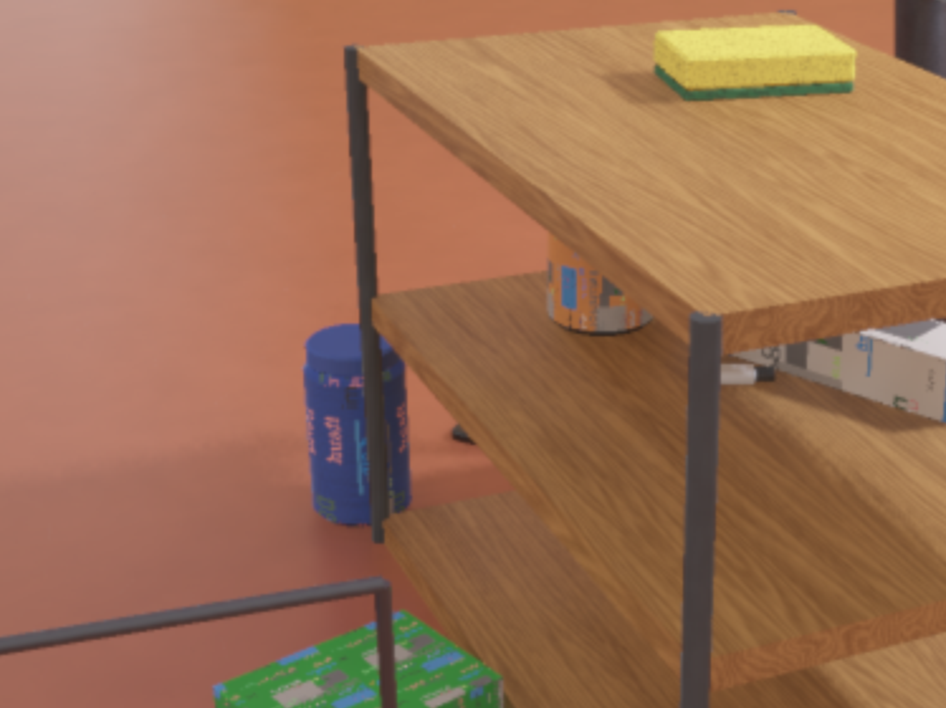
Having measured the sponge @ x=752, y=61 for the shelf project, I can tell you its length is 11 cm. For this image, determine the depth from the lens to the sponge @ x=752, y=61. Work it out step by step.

Physical size = 11.0 cm, as given
Edge pixels: (656, 67), (853, 58)
Apparent size = √((853 − 656)² + (67 − 58)²) = 197 px
Focal length ≈ 1810 px
Distance = focal length × physical size / apparent size = 1810 × 11.0 / 197 = 101.1 cm
